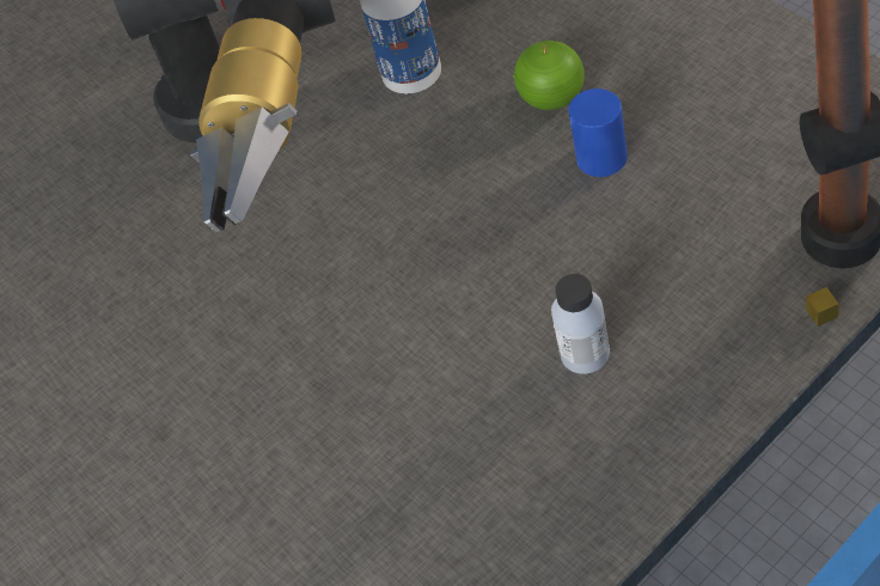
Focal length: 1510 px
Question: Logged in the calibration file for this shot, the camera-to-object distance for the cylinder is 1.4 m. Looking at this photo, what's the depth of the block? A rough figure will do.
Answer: Depth: 1.3 m.

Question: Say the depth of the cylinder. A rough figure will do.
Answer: According to the information above, 1.4 m.

